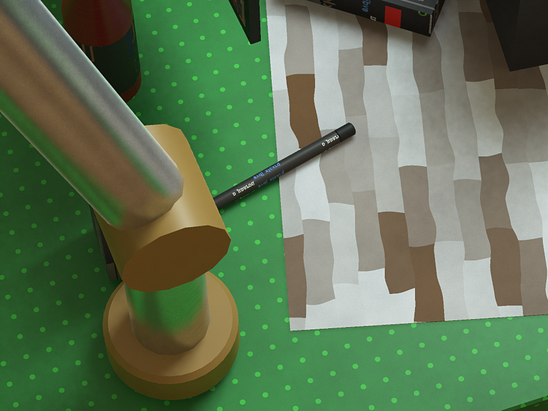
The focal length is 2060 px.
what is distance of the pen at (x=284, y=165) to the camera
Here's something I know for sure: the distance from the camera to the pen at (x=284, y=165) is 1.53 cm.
1.53 cm can't be right. It looks like about 1.53 m.
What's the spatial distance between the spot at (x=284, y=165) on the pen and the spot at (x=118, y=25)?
0.16 m
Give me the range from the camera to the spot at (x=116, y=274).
1.49 m
